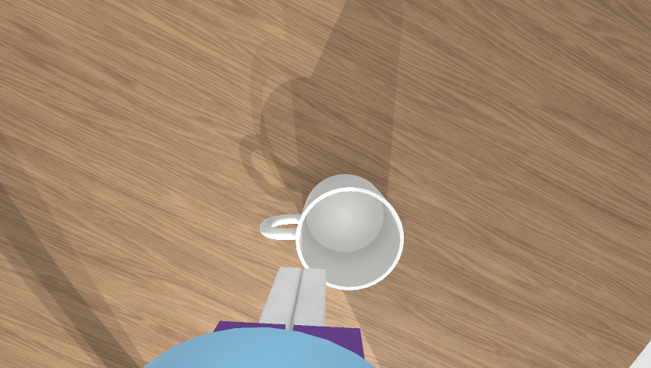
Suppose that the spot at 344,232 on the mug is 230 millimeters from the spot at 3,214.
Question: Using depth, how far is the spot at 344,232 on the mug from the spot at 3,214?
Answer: The spot at 344,232 on the mug and the spot at 3,214 are 230 millimeters apart.

